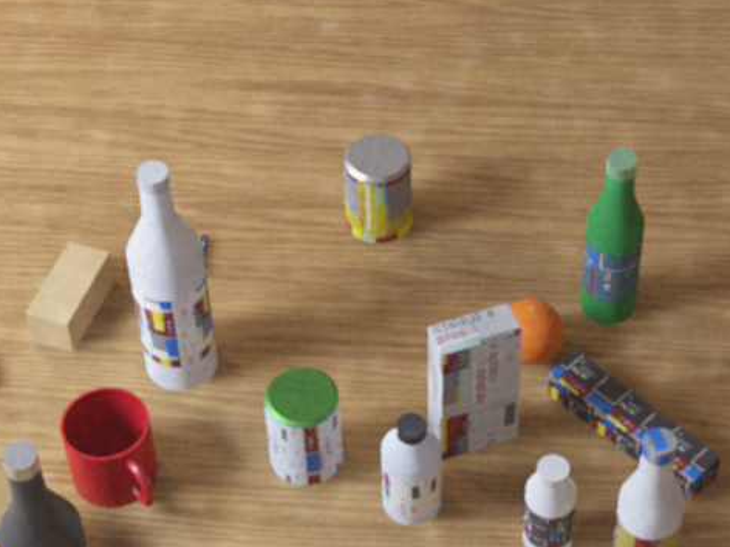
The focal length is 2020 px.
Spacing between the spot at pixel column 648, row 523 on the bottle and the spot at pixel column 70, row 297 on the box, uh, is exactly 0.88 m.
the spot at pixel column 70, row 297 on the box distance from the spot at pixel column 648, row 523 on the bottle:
0.88 m.
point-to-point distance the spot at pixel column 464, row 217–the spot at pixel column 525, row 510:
0.51 m.
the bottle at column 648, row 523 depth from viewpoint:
2.39 m.
